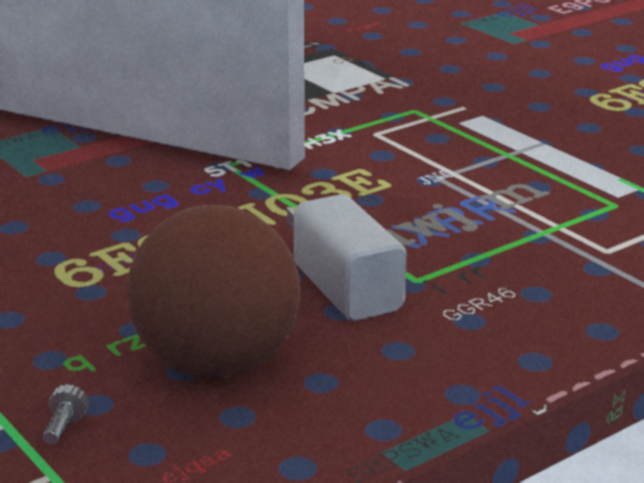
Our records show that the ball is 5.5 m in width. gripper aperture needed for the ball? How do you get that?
5.5 m can't be right, so I'll go by the picture.
Depth ≈ 43.0 cm
Opposite edges: (127, 291), (299, 291)
Size in the image = 299 - 127 = 172 px
Focal length ≈ 1340 px
True size = depth · size in the image / focal length = 43.0 · 172 / 1340 = 5.5 cm
